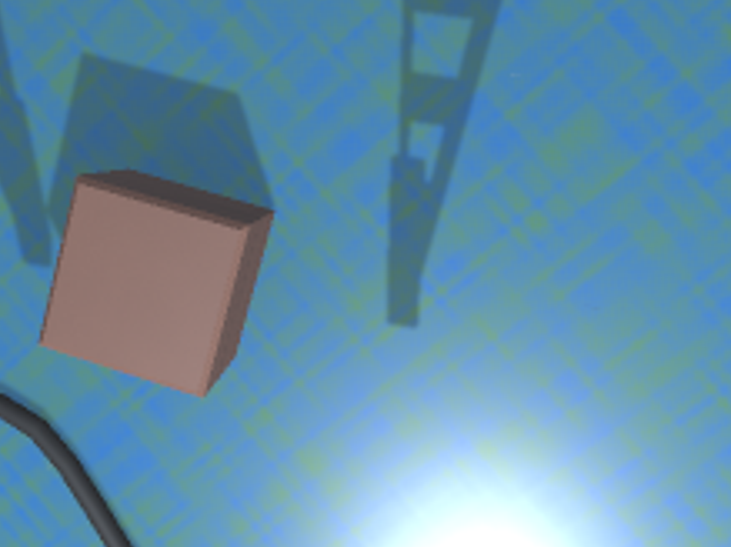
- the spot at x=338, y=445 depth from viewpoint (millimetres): 223
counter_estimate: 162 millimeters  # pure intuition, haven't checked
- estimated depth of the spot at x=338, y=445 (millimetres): 223
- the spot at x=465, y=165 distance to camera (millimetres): 211
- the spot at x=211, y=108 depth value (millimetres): 212
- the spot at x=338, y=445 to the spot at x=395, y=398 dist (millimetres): 19
